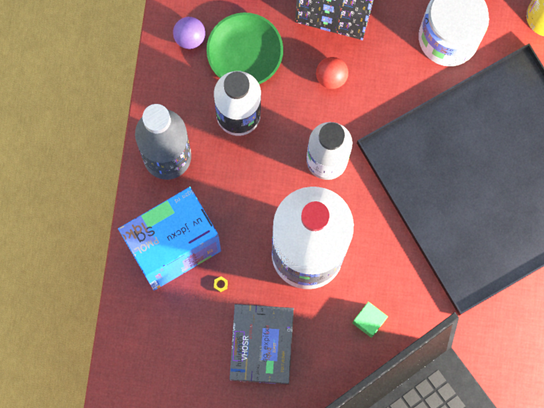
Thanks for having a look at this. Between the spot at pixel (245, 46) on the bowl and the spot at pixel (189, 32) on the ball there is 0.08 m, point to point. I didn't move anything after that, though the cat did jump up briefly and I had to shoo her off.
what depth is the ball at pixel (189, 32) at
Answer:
Depth: 2.17 m.
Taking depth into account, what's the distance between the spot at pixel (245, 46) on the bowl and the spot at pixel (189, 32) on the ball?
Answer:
I get 0.08 m.
